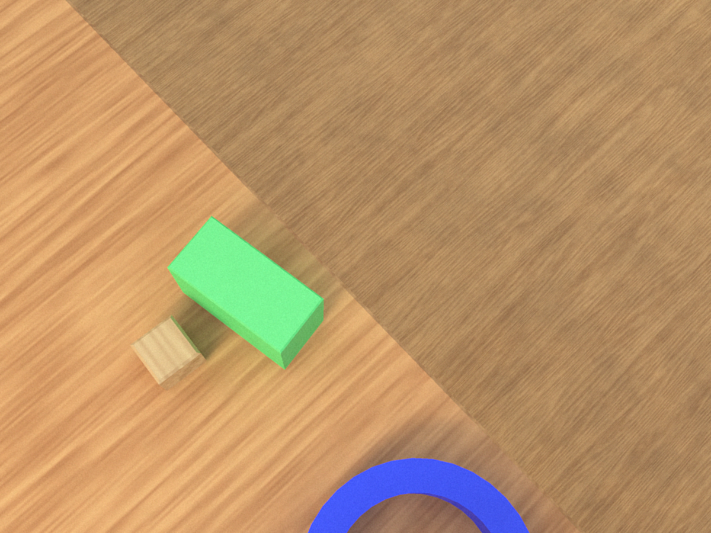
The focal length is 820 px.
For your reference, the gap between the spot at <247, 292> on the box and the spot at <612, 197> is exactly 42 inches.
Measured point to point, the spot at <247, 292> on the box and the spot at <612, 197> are 42 inches apart.
